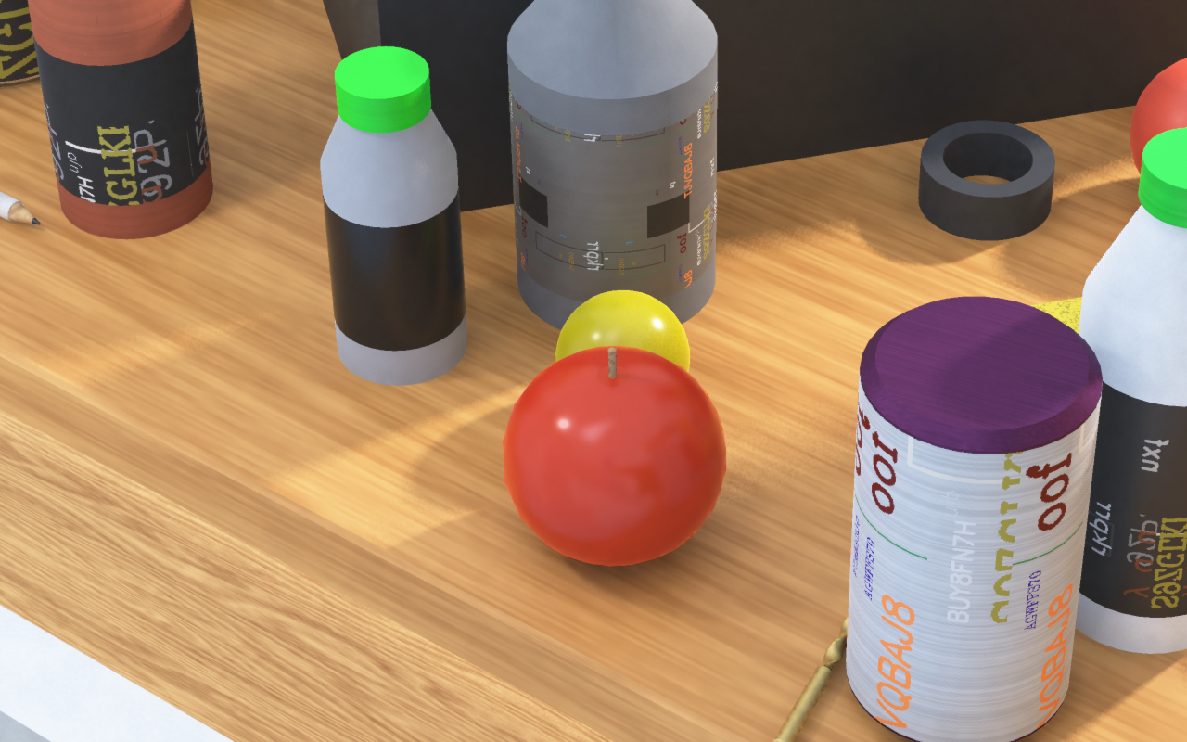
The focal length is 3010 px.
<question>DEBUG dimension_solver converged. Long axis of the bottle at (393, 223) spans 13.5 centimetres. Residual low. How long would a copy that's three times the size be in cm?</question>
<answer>40.5 centimetres</answer>
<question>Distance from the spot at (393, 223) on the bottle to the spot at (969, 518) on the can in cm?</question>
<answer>28.1 centimetres</answer>
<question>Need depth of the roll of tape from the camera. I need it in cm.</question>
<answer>122.5 centimetres</answer>
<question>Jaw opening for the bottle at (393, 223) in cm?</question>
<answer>5.1 centimetres</answer>
